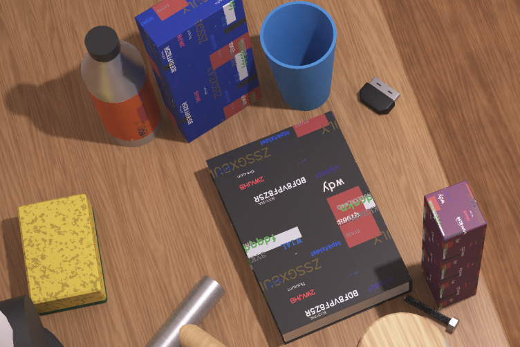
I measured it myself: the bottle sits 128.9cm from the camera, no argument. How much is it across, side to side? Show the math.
Distance from the camera ≈ 128.9 cm (from the question)
Edges: (90, 96), (148, 75)
Size in pixels = sqrt((148 - 90)^2 + (96 - 75)^2) = 62 px
Focal length ≈ 1380 px
Actual size = distance from the camera * size in pixels / focal length = 128.9 * 62 / 1380 = 5.8 cm
